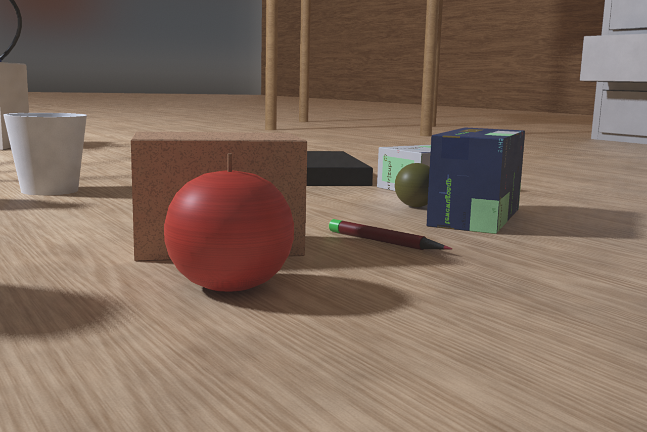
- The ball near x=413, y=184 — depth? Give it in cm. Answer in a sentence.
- Along the camera's viewing axis, the ball near x=413, y=184 is 65 centimeters out.
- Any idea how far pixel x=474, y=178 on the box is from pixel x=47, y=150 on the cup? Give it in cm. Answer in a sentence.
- The direct distance between pixel x=474, y=178 on the box and pixel x=47, y=150 on the cup works out to 41.5 centimeters.
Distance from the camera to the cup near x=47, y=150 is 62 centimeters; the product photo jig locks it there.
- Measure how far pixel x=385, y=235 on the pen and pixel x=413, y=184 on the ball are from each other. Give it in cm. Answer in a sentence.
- Taking depth into account, pixel x=385, y=235 on the pen and pixel x=413, y=184 on the ball are 13.6 centimeters apart.
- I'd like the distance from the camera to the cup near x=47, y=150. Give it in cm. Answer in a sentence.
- The range from the camera to the cup near x=47, y=150 is 62 centimeters.
